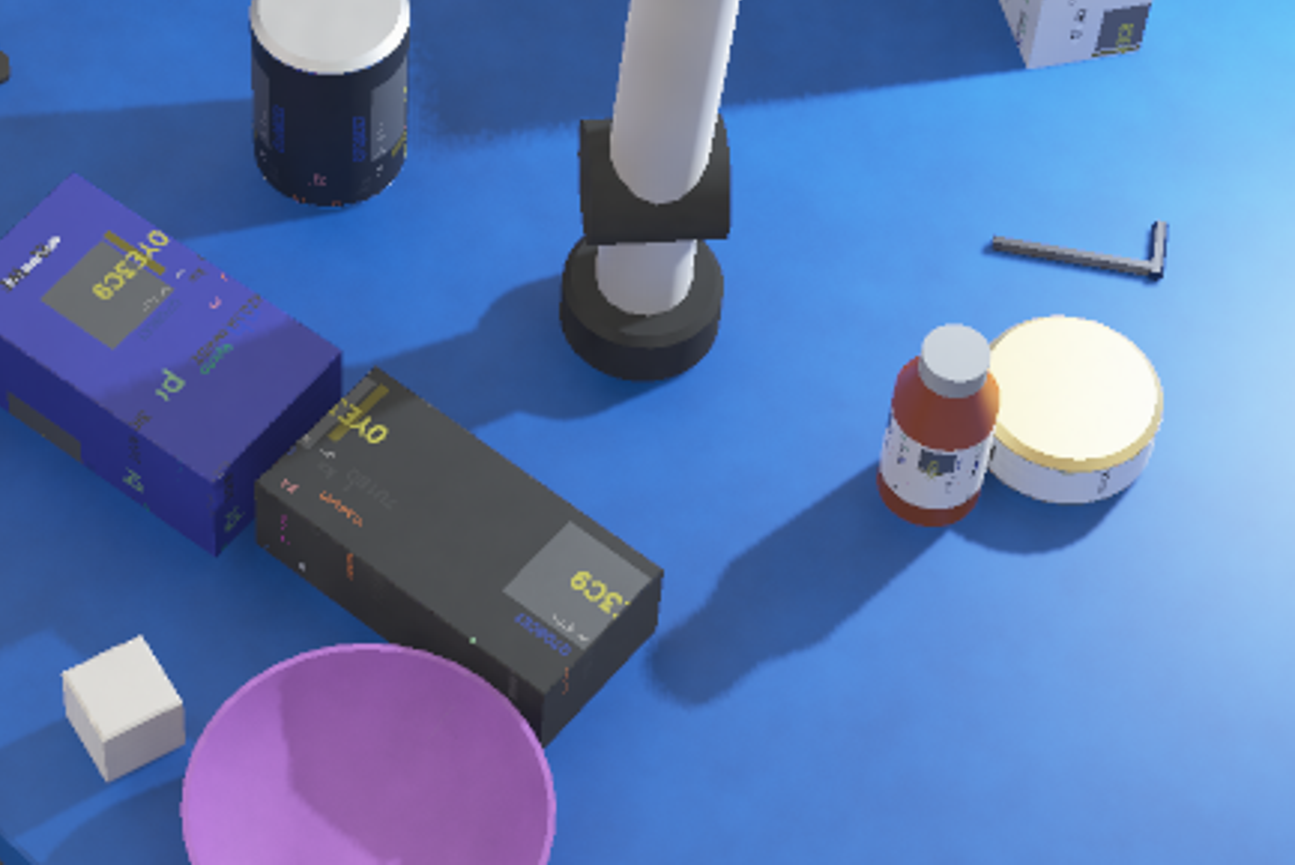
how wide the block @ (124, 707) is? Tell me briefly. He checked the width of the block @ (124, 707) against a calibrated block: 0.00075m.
I think there's been a mix-up: it looks like 0.04m, not 0.00075m.

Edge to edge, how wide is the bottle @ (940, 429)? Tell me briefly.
Probably around 0.05m.

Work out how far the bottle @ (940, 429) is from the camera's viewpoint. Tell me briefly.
1.7m from the camera.

